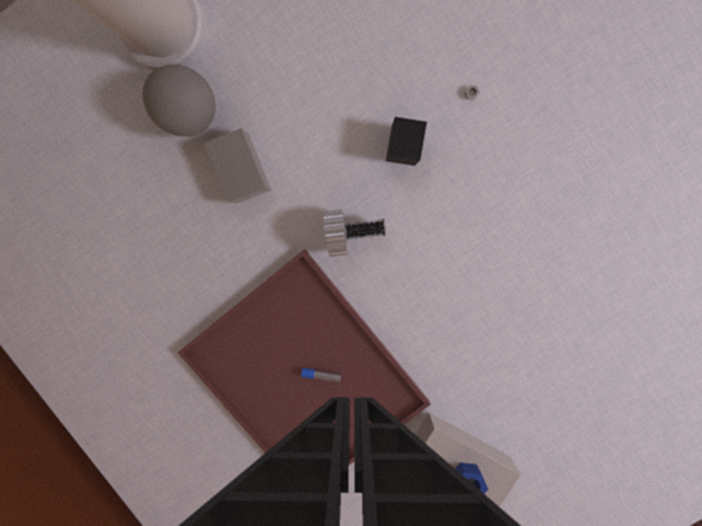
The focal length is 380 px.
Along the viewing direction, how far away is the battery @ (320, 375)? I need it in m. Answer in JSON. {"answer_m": 0.432}
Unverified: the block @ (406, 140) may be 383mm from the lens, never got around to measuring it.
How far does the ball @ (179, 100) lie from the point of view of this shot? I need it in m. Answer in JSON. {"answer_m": 0.354}
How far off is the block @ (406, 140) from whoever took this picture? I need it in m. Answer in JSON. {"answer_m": 0.376}
